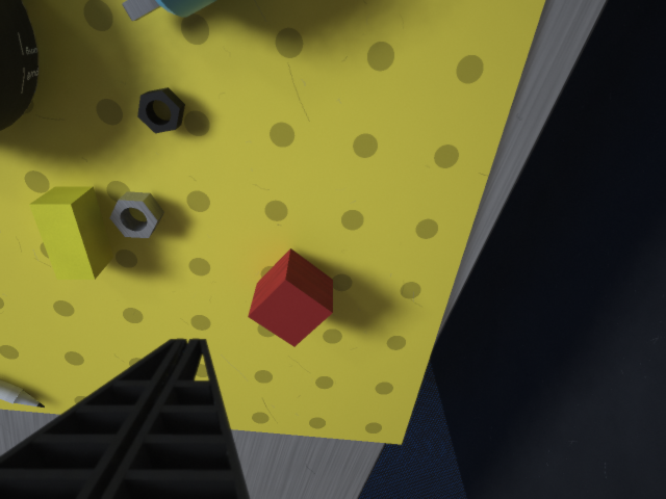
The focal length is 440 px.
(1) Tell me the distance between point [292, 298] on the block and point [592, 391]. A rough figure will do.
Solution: 0.41 meters.
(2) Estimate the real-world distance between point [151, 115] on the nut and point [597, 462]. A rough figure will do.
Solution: 0.5 meters.
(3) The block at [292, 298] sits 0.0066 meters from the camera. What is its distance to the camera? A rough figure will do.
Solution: That 0.0066 meters doesn't fit this picture. I'd estimate 0.21 meters.
